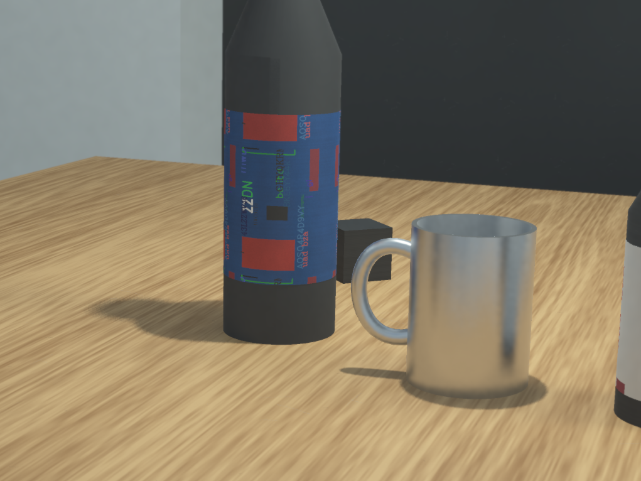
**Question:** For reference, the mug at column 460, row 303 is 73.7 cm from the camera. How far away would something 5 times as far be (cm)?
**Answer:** 368.5 cm.

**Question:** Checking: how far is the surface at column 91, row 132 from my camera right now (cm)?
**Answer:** 328.2 cm.

